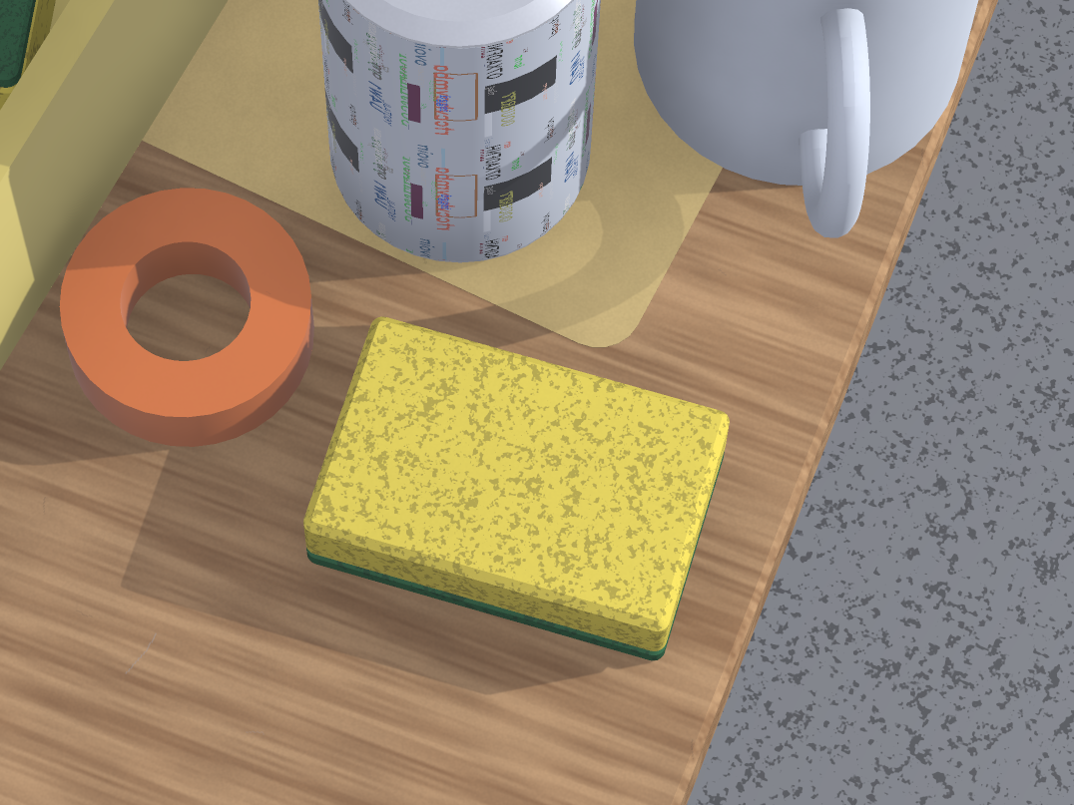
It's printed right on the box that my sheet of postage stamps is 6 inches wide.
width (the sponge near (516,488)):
2.4 inches
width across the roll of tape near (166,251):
2.4 inches
